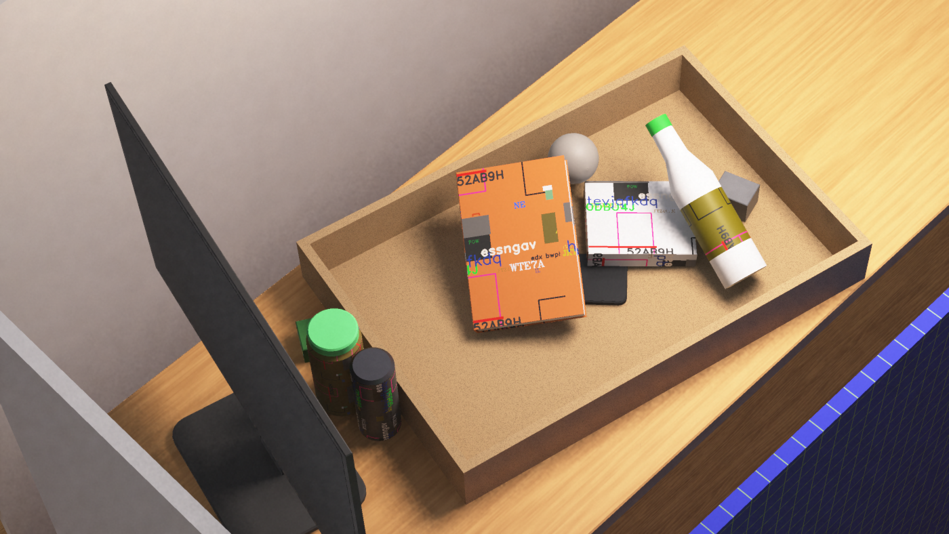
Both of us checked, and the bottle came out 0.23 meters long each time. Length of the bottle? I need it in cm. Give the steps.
Actual size ≈ 23.0 cm (from the question)
Answer: 23.0 cm
